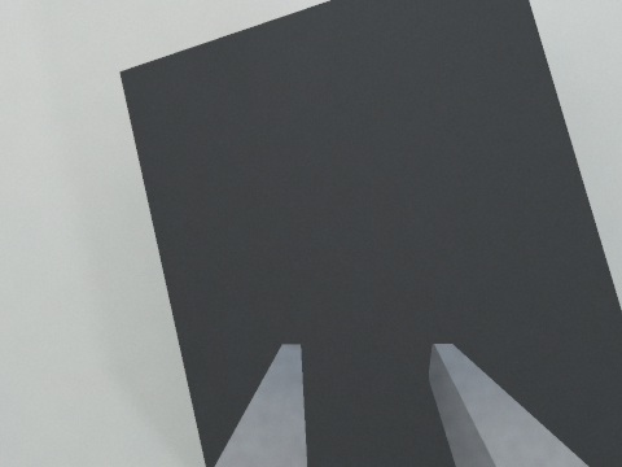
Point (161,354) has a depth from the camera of 11in.
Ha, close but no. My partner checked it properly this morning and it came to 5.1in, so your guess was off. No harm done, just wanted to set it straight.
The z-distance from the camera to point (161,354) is 5.1in.
